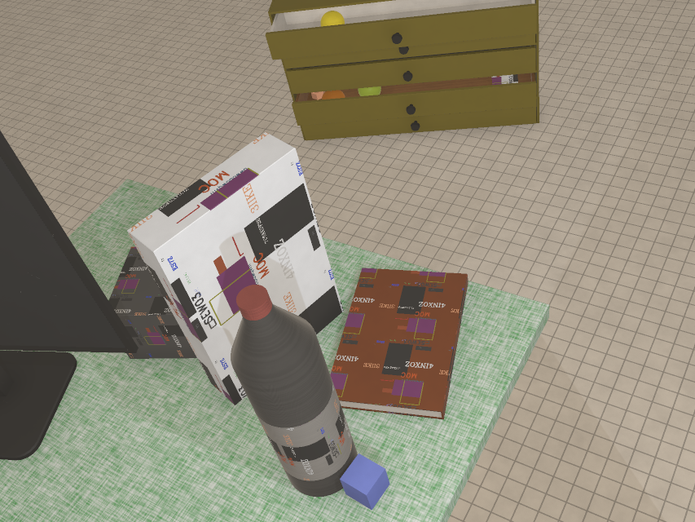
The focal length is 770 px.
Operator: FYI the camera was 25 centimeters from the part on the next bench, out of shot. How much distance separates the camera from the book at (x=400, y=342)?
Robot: 100.4 centimeters
